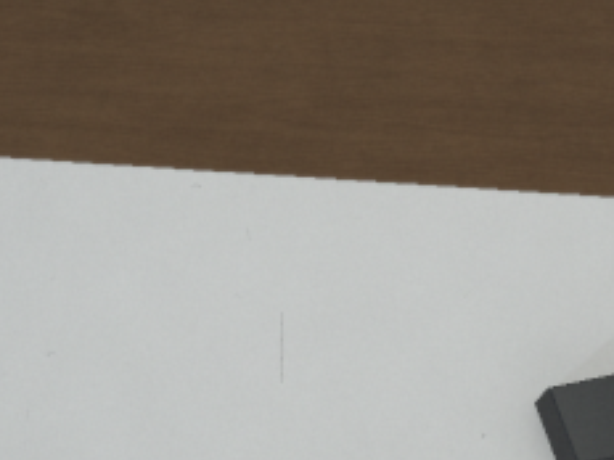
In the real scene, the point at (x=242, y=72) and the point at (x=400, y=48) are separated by 24 centimeters, point to point.
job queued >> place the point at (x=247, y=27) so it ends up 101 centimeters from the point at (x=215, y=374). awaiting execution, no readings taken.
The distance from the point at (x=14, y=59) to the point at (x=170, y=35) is 24 centimeters.
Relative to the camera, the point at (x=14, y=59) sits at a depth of 133 centimeters.
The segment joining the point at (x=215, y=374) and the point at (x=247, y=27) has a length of 100 centimeters.
